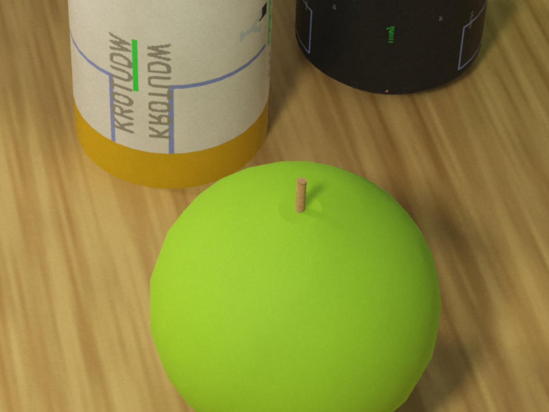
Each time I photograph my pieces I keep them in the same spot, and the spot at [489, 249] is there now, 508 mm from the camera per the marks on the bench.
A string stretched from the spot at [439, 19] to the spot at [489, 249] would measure 67 mm.
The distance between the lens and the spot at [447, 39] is 534 mm.
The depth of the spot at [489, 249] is 508 mm.
